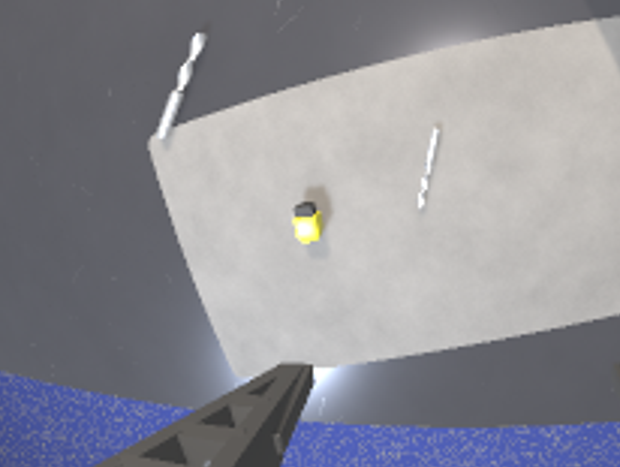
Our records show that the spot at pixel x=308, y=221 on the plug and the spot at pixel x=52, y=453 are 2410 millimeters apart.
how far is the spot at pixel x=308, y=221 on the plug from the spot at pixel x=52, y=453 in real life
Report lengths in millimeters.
2410
